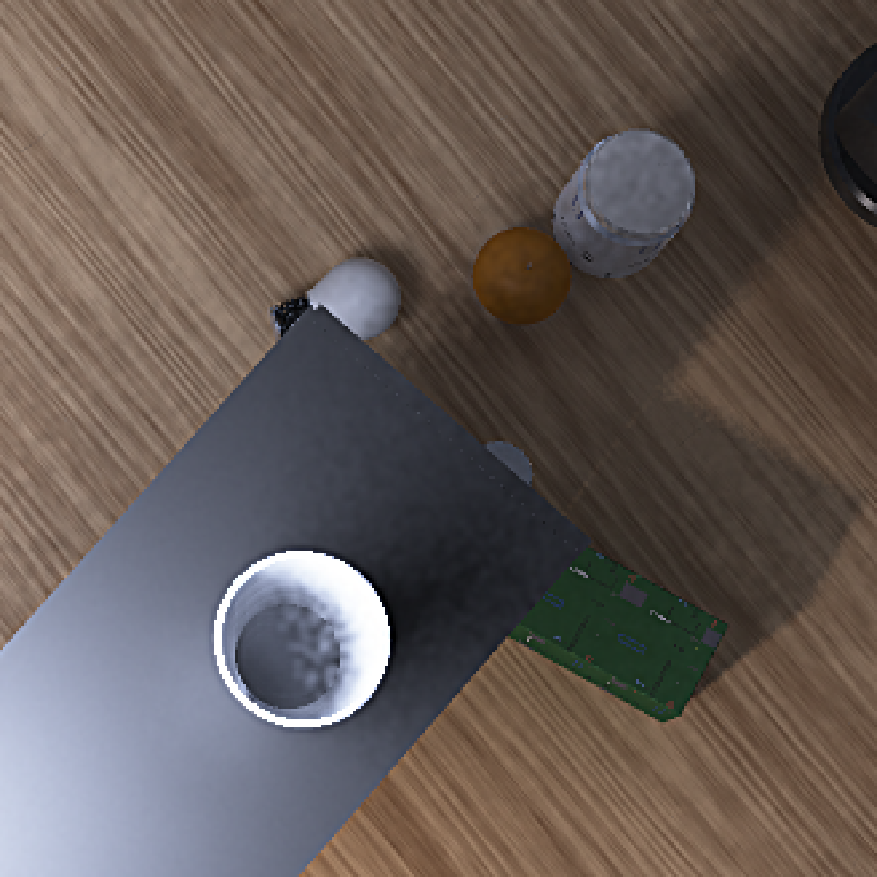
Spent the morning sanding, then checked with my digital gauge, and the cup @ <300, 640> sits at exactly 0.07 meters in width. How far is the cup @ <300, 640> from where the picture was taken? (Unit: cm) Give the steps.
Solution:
Actual size = 7.0 cm (given)
Edge pixels: (239, 578), (362, 701)
Size in the image = sqrt((362 - 239)**2 + (701 - 578)**2) = 174 px
Focal length ~ 3970 px
Depth = focal length * actual size / size in the image = 3970 * 7.0 / 174 = 159.7 cm
